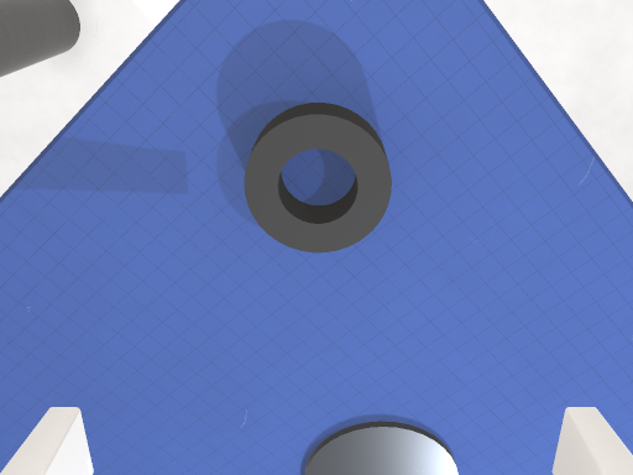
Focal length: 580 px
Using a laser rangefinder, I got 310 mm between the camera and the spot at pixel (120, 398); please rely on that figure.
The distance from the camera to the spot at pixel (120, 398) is 310 mm.
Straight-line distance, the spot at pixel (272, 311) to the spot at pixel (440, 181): 101 mm.
